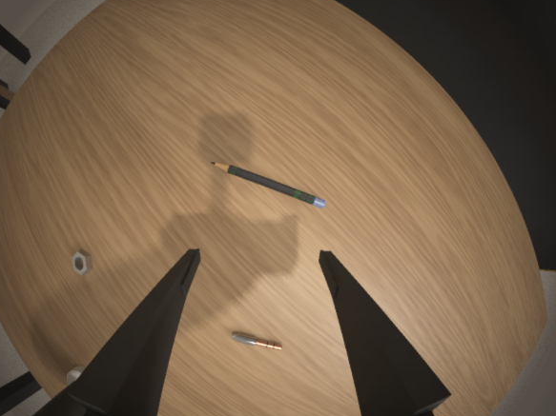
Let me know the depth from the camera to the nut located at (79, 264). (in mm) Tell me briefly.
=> 207 mm.
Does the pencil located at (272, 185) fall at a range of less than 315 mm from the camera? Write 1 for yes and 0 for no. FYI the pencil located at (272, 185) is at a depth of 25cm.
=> 1
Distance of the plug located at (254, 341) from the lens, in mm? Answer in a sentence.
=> That's 230 mm.
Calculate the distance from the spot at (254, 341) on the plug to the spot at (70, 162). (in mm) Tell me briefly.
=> Straight line: 361 mm.
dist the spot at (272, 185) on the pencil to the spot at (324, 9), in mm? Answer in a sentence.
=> I get 345 mm.
